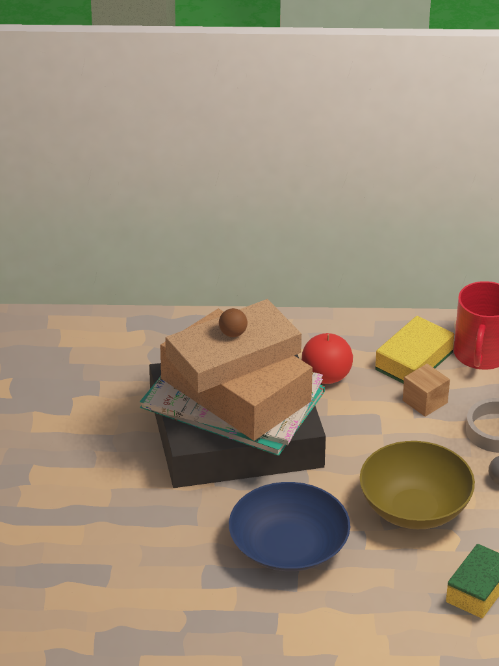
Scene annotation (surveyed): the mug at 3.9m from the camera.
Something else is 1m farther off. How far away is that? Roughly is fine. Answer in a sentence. It works out to 4.9m.
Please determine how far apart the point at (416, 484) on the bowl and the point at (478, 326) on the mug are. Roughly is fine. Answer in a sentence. I get 0.4m.
